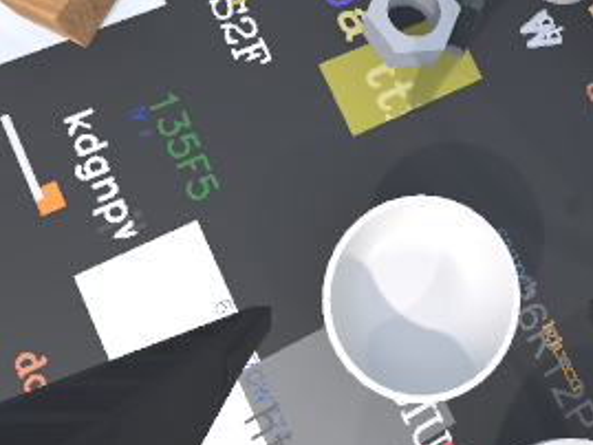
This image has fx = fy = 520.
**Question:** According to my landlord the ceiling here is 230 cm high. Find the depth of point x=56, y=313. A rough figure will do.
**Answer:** That's 24 cm.

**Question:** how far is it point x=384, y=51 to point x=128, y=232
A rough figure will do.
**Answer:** I get 14 cm.

